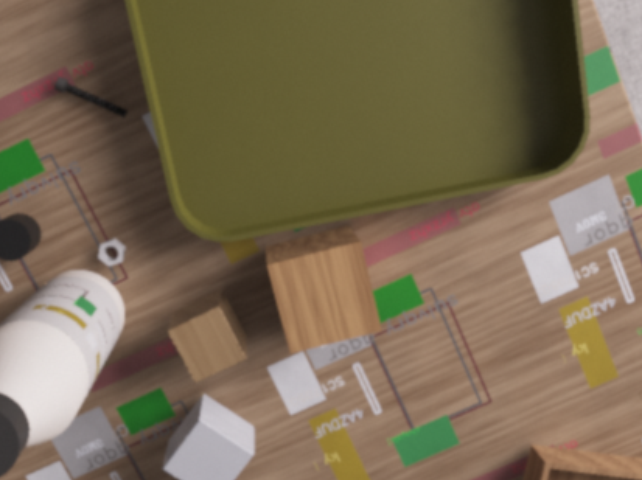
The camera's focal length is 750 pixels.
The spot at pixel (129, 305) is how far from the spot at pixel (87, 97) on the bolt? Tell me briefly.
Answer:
Somewhere around 11.8 cm.
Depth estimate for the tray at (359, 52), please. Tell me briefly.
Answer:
Around 40.2 cm.
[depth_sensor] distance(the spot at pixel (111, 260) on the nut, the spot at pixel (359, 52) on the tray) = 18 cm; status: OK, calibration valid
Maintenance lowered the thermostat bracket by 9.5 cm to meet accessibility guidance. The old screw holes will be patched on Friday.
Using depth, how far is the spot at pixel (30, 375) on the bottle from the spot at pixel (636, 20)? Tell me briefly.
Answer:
Straight line: 123.3 cm.
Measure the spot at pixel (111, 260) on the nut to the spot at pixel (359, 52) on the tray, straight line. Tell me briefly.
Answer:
I'll go with the given 18 cm.
